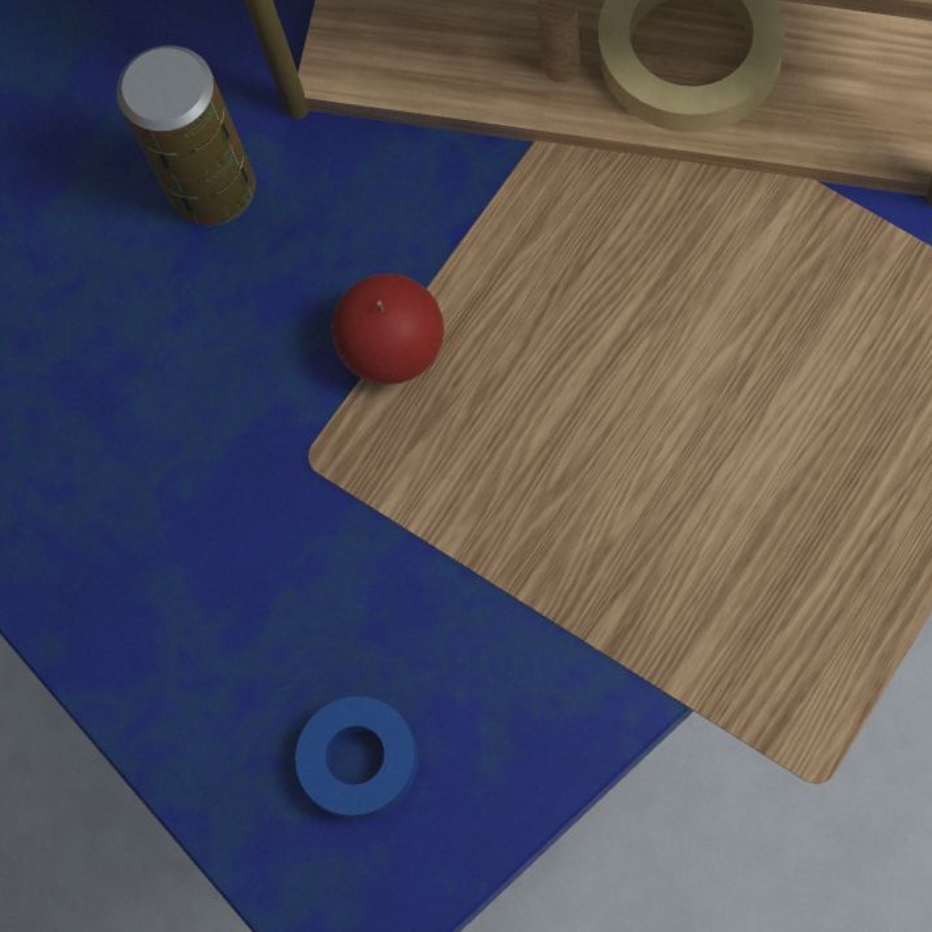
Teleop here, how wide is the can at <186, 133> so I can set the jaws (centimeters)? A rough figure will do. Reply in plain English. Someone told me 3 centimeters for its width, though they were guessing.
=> I'd put it at 5 centimeters.
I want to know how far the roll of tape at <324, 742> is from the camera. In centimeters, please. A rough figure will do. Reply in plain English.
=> I'd estimate 109 centimeters.
